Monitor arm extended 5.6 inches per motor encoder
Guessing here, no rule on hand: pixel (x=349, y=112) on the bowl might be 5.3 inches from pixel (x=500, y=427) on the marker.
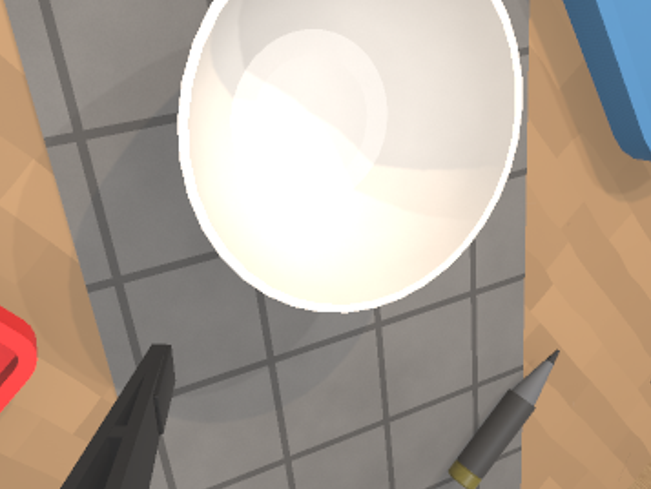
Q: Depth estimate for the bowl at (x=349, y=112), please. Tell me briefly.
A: Roughly 9.2 inches.
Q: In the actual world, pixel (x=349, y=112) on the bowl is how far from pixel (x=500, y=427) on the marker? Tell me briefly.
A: 7.4 inches or so.
